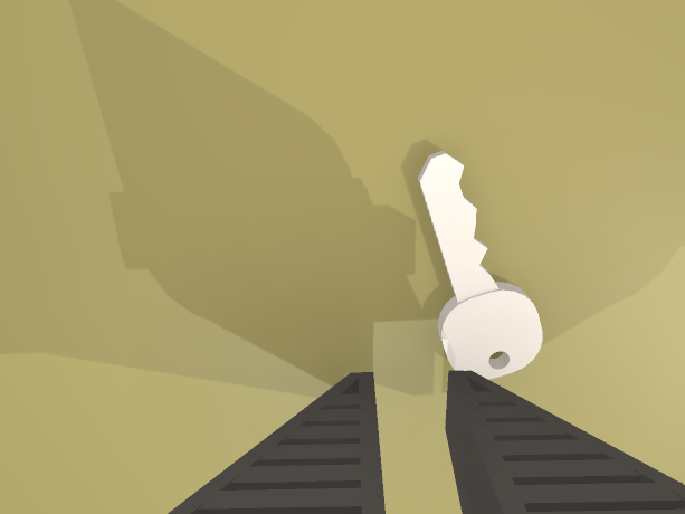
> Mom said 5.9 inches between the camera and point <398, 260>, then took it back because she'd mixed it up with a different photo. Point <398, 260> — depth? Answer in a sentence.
It's about 3.8 inches away.
